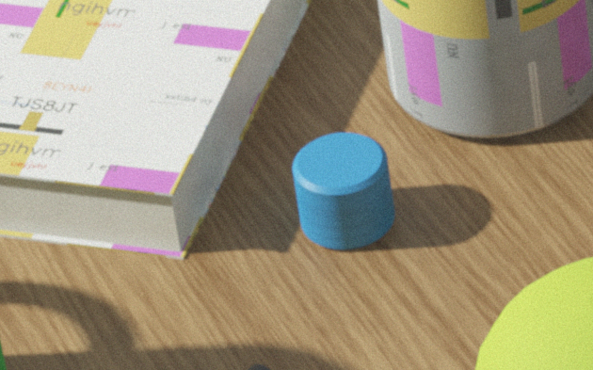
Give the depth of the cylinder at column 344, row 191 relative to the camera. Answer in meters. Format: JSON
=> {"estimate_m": 1.52}
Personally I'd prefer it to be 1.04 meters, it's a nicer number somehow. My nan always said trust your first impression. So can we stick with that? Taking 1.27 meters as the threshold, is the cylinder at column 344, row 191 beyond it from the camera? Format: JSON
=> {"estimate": true}
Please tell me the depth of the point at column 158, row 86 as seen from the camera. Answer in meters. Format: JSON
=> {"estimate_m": 1.56}
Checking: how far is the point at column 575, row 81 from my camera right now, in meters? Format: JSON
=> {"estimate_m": 1.56}
